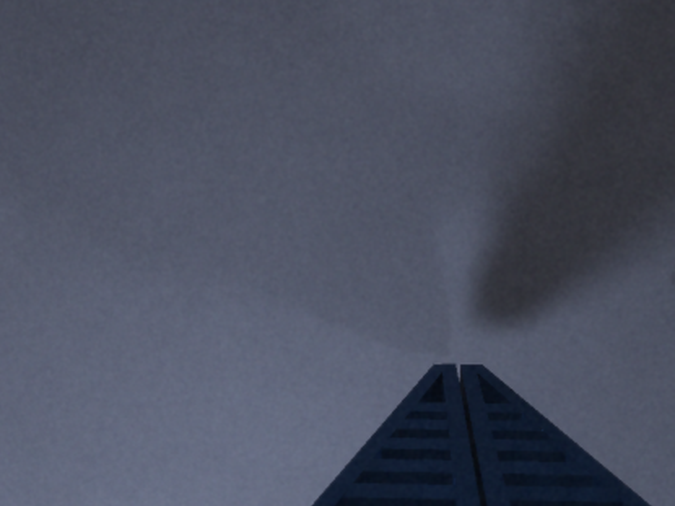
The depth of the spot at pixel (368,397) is 170 millimeters.
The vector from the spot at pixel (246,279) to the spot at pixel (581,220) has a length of 78 millimeters.
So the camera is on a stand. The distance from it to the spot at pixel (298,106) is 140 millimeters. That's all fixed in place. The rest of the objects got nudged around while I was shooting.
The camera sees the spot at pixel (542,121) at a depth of 131 millimeters.
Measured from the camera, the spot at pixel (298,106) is 140 millimeters away.
